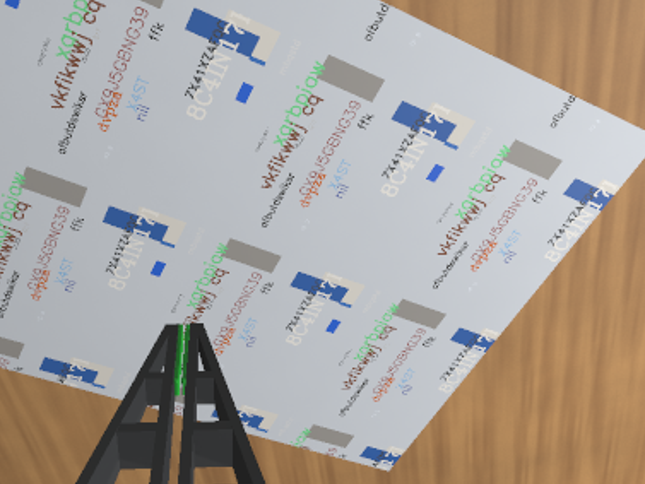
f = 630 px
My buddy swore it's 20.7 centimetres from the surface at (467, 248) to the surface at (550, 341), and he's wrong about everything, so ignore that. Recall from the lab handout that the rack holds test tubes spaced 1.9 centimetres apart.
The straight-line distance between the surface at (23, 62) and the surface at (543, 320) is 25.2 centimetres.
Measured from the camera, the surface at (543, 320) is 31.5 centimetres away.
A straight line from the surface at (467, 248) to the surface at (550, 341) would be 7.4 centimetres long.
